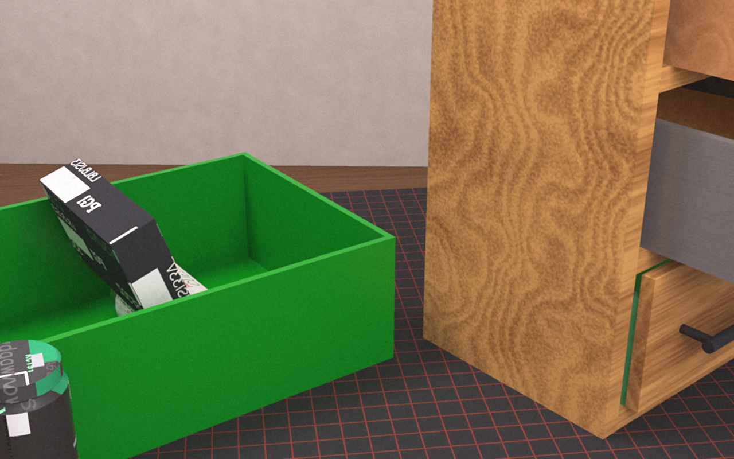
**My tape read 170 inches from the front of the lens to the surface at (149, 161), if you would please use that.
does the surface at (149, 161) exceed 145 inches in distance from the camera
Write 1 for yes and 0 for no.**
1

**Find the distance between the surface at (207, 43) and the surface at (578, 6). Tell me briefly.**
It comes to 129 inches.

